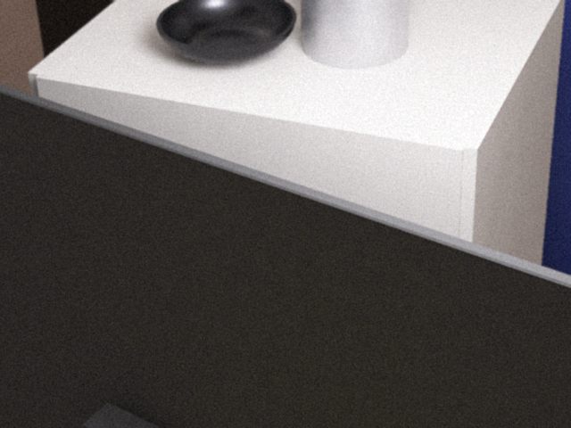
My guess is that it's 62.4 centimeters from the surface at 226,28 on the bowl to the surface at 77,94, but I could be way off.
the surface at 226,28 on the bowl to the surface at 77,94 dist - 12.8 centimeters
